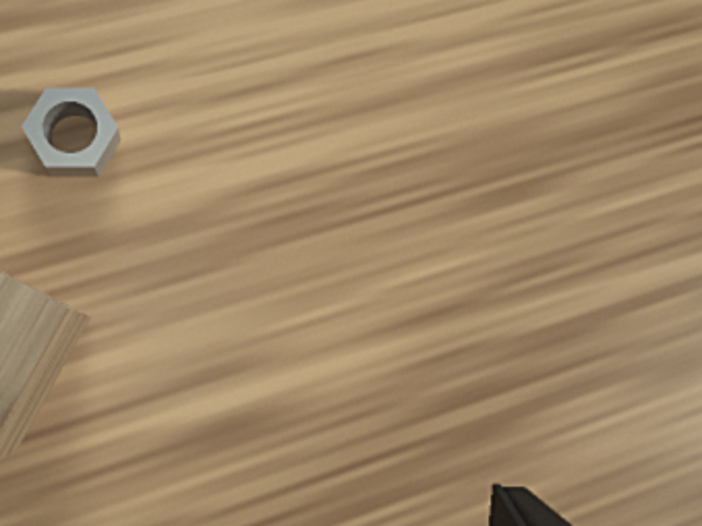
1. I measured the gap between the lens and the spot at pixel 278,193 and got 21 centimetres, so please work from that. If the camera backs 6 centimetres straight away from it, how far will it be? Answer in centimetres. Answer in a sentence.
Going by the figure you gave, it's 27 centimetres.
